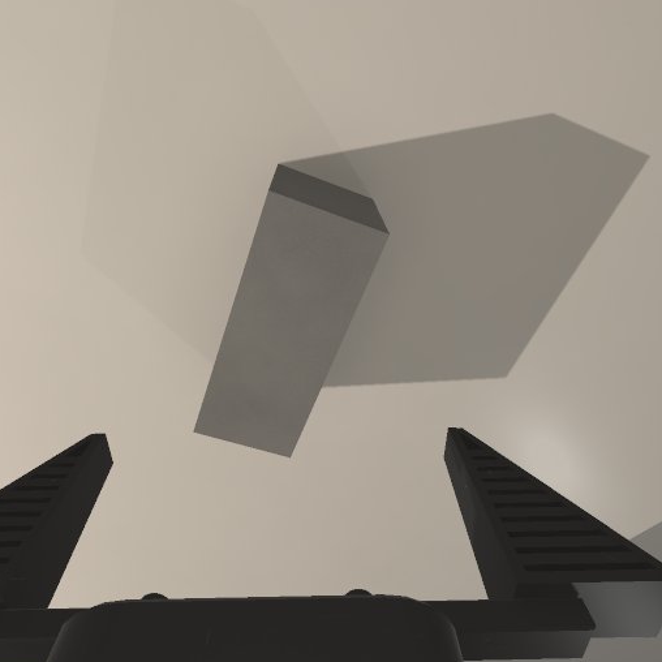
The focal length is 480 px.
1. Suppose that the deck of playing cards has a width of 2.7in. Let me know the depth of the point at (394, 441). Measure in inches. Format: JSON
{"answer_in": 10.8}
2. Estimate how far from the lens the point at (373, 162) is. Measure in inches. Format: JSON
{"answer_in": 7.9}
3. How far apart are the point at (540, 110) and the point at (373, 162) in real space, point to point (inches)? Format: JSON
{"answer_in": 2.7}
